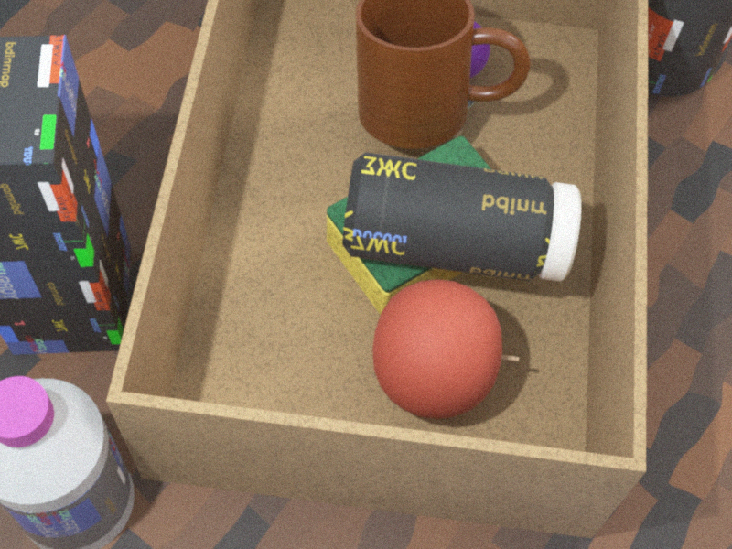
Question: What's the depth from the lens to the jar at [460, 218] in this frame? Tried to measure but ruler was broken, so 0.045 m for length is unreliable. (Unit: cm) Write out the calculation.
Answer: True span ≈ 13.0 cm
Opposite edges: (346, 202), (577, 234)
Span in the image = √((577 − 346)² + (234 − 202)²) = 233 px
Focal length ≈ 1100 px
Depth = focal length × true span / span in the image = 1100 × 13.0 / 233 = 61.4 cm
